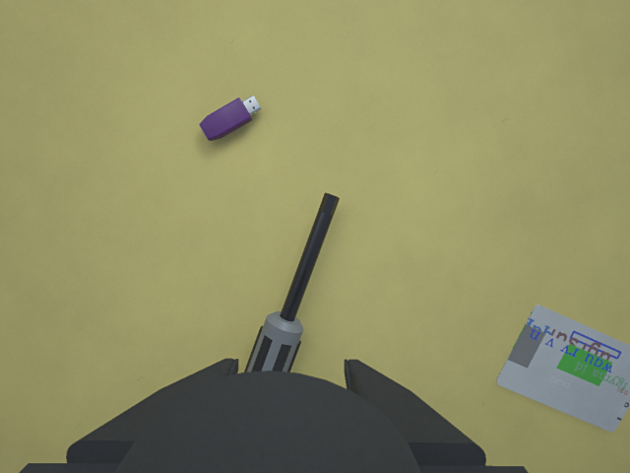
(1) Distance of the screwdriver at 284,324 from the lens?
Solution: The screwdriver at 284,324 has a depth from the camera of 0.17 m.
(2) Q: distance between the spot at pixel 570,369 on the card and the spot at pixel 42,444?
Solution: From the spot at pixel 570,369 on the card to the spot at pixel 42,444 it is 0.32 m.
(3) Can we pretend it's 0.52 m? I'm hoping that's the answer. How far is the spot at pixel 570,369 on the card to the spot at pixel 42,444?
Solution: Straight-line distance, the spot at pixel 570,369 on the card to the spot at pixel 42,444: 0.32 m.
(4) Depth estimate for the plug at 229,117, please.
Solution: Along the camera's viewing axis, the plug at 229,117 is 0.17 m out.
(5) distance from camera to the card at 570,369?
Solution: The card at 570,369 sits 0.21 m from the camera.
